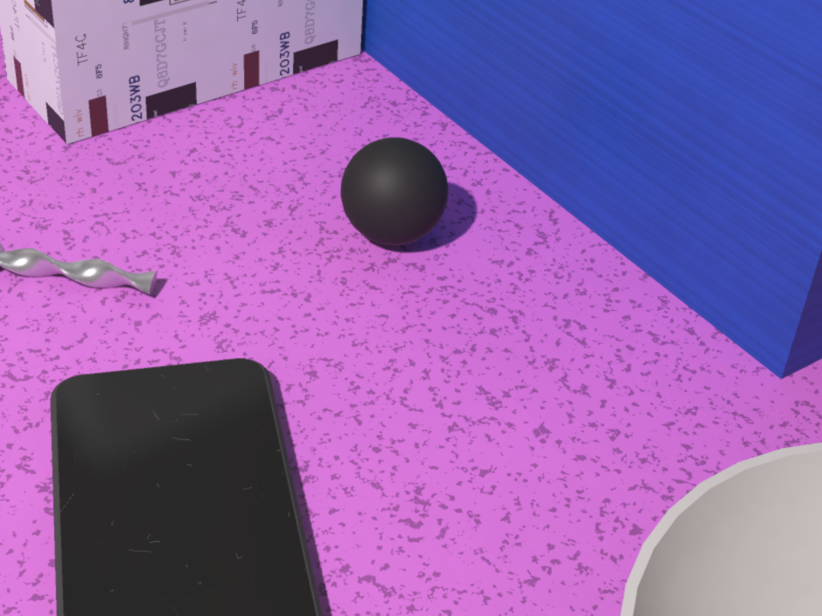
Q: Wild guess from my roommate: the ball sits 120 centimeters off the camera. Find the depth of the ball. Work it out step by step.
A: Physical size: about 4.0 cm
Edges: (356, 229), (432, 153)
Apparent size = sqrt((432 - 356)^2 + (229 - 153)^2) = 107 px
Focal length: about 1340 px
Distance from the camera = focal length * physical size / apparent size = 1340 * 4.0 / 107 = 50.1 cm
